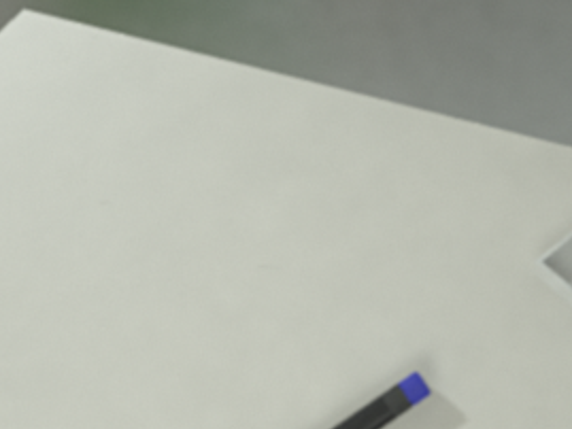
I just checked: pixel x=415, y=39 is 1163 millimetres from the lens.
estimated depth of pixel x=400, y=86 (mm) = 1100
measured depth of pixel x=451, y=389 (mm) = 256
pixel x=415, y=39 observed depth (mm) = 1163
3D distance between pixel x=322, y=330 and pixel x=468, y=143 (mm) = 138
